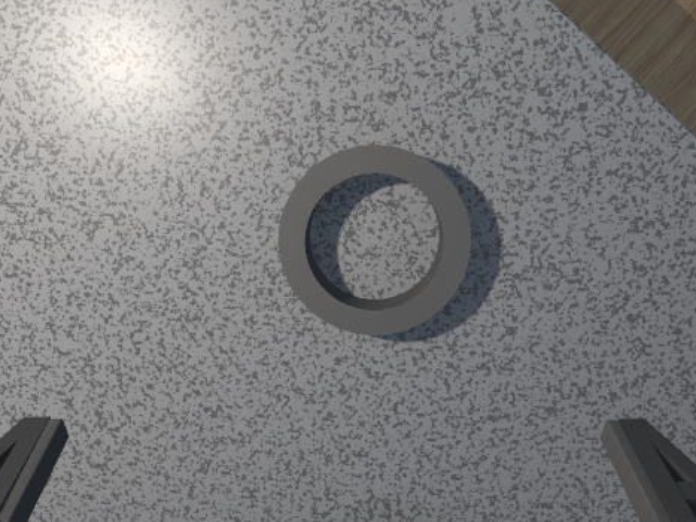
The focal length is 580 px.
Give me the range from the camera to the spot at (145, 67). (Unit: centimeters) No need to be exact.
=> 33 cm
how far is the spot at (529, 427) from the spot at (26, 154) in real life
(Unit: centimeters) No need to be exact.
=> 35 cm
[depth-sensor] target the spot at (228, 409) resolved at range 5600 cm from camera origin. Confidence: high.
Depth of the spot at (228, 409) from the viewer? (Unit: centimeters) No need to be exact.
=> It looks closer to 37 cm, so I'd double-check that 5600 cm.
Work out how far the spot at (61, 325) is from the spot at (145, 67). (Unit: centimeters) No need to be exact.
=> 17 cm
